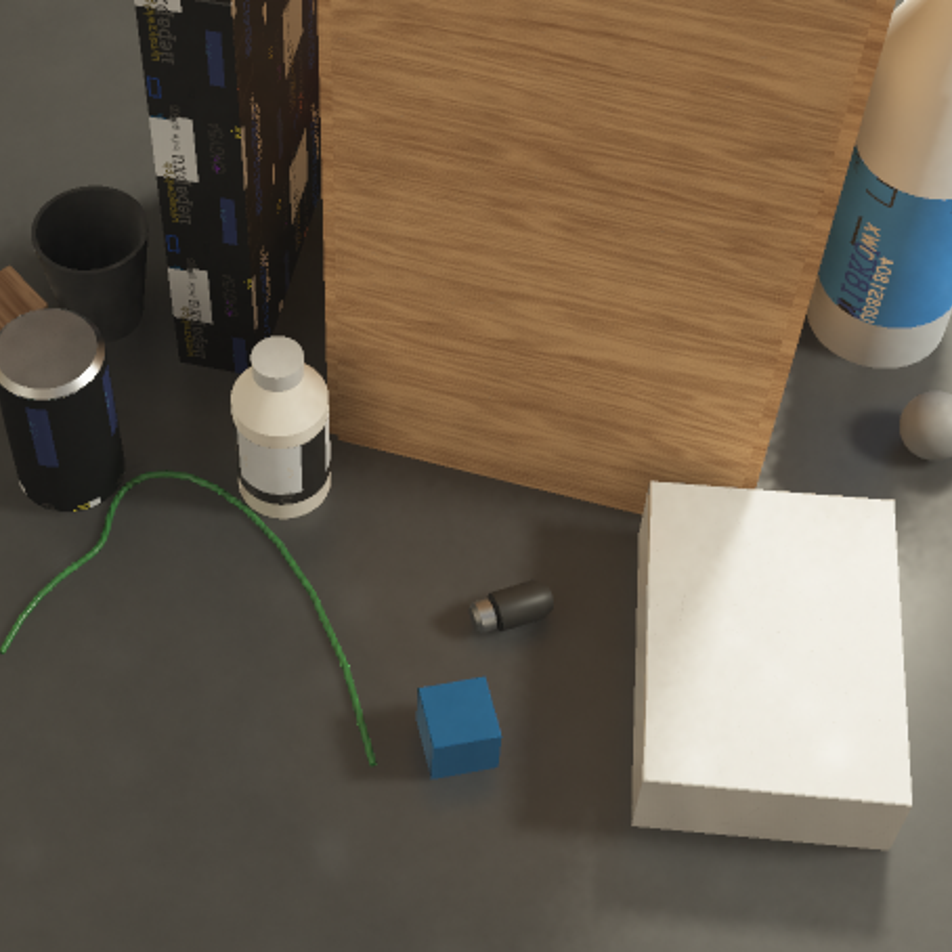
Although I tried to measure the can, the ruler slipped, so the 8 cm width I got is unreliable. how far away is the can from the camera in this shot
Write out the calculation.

Actual size ≈ 6.4 cm
Endpoints: (4, 424), (112, 397)
Size in pixels = sqrt((112 - 4)^2 + (424 - 397)^2) = 111 px
Focal length ≈ 1980 px
Distance from the camera = focal length * actual size / size in pixels = 1980 * 6.4 / 111 = 114.2 cm
